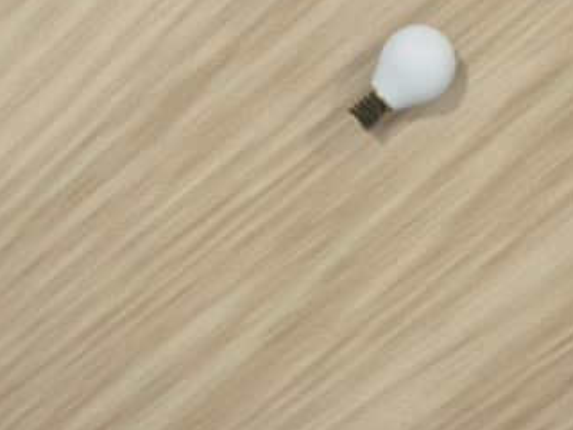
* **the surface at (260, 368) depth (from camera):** 33 centimetres.
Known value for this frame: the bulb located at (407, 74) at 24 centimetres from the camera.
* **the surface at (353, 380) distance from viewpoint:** 31 centimetres.
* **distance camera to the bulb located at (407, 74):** 24 centimetres.
